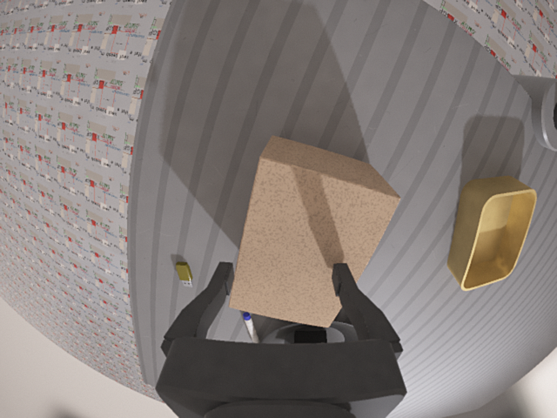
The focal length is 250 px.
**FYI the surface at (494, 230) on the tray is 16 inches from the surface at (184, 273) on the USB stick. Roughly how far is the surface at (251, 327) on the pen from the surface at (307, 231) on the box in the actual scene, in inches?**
~9.1 inches.

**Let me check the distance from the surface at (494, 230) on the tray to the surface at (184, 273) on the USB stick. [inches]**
16 inches.

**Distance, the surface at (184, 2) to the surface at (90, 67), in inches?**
~51.1 inches.

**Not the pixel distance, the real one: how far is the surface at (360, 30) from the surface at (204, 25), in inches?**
~5.4 inches.

